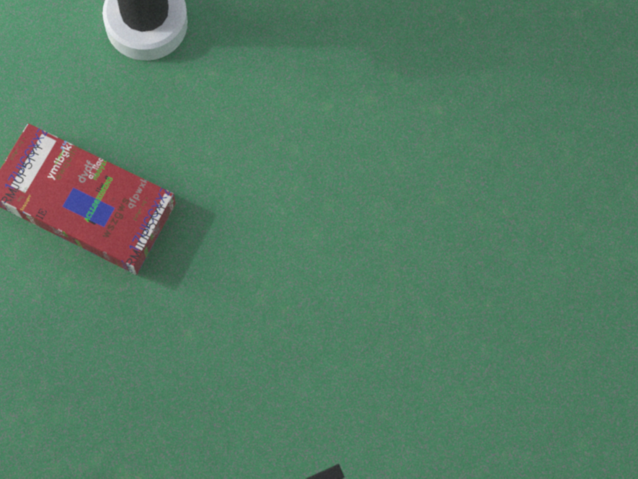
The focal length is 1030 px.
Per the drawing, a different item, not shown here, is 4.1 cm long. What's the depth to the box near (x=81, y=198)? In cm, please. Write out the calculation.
Real span ≈ 17.4 cm
Edge pixels: (6, 160), (157, 235)
Apparent span = sqrt((157 - 6)^2 + (235 - 160)^2) = 169 px
Distance = focal length * real span / apparent span = 1030 * 17.4 / 169 = 106.0 cm
